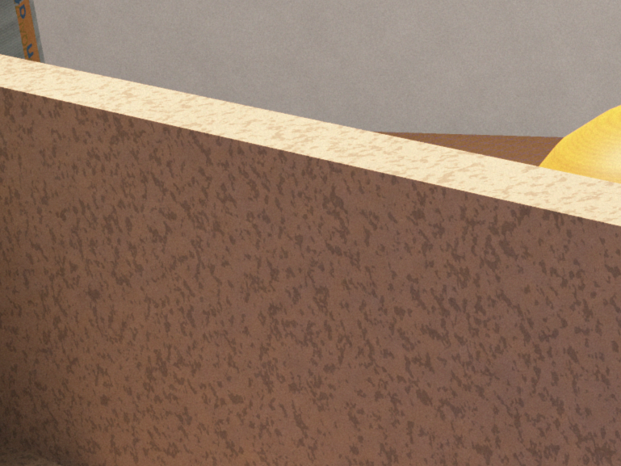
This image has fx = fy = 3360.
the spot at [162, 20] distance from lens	433.3 centimetres.
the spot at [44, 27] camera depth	445.8 centimetres.
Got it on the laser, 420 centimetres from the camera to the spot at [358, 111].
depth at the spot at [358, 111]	420 centimetres.
